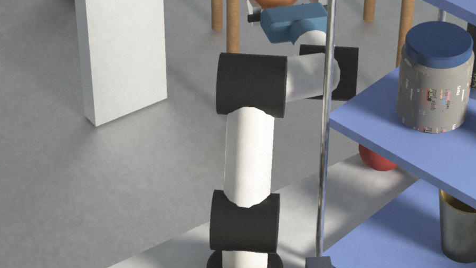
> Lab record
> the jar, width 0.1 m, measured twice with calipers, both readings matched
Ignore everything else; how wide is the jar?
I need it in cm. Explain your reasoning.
Actual size ~ 10.0 cm, as given
There's nothing to calculate: the width is 10.0 cm.
